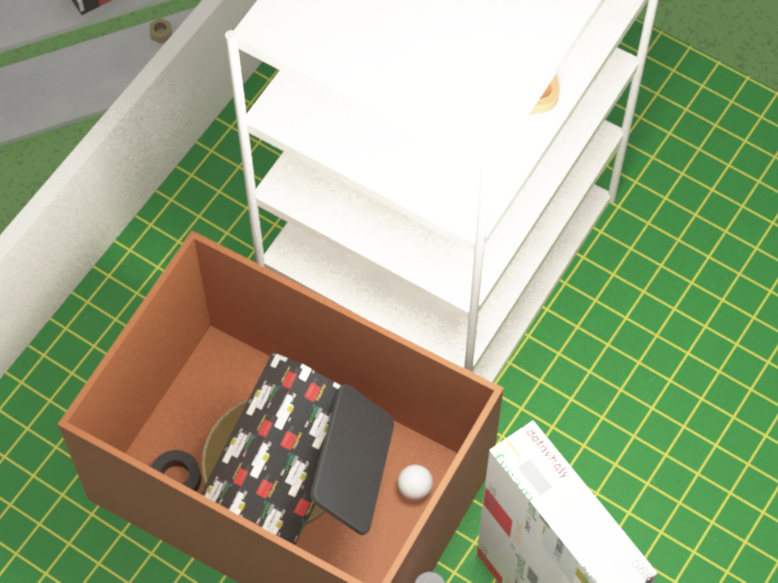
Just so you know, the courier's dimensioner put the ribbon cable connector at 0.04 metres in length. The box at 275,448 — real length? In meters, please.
0.17 metres
